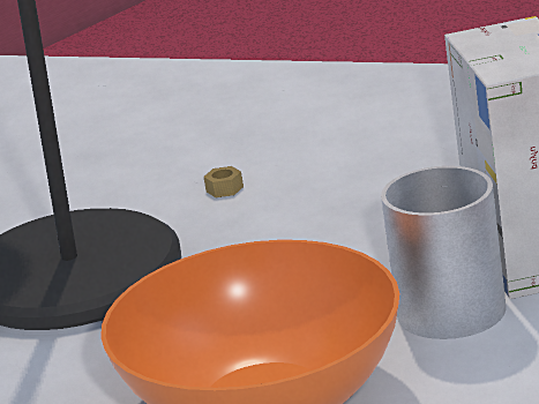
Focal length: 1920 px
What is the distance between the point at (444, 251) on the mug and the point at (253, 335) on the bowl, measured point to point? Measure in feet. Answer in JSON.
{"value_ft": 0.5}
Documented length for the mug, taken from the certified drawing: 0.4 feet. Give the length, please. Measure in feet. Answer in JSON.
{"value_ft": 0.4}
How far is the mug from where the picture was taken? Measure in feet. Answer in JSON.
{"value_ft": 4.2}
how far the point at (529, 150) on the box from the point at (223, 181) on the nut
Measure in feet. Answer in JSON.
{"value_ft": 1.1}
